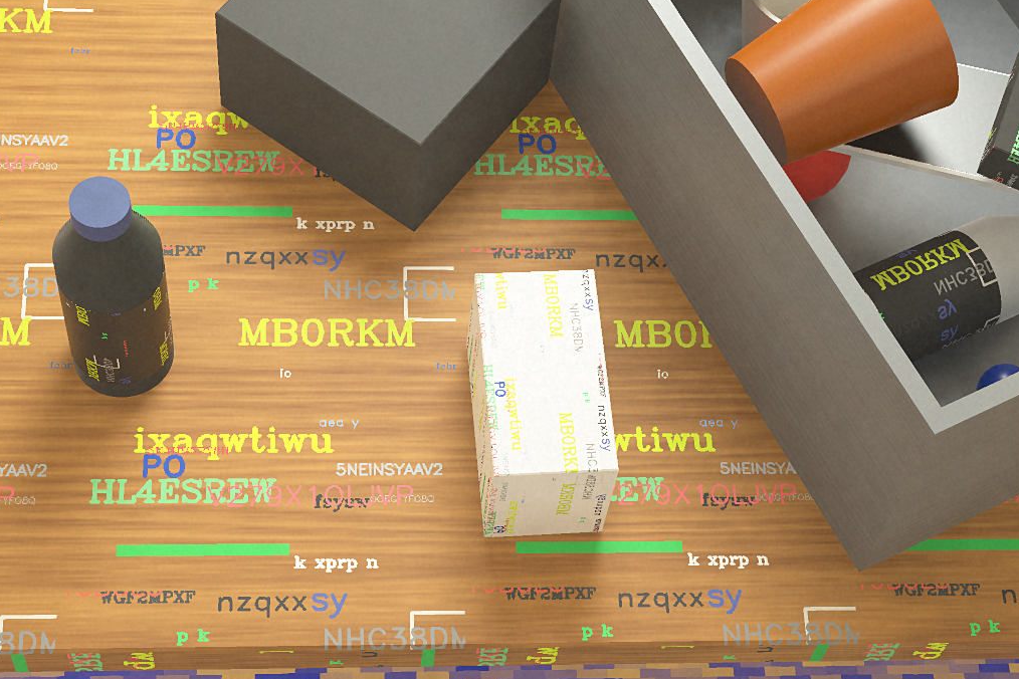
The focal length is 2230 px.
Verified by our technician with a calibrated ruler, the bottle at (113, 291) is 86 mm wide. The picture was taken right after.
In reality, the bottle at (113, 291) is 86 mm wide.
